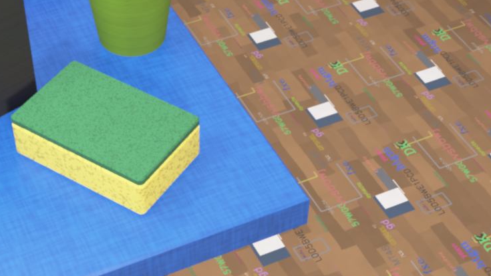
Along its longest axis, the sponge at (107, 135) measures 11.5 centimeters.
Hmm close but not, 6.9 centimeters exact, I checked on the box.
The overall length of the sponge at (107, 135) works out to 6.9 centimeters.
